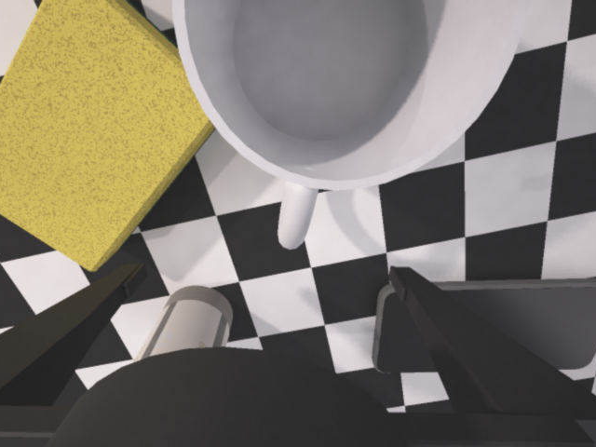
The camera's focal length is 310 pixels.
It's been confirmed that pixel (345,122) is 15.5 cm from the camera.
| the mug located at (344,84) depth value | 14.8 cm. |
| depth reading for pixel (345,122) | 15.5 cm. |
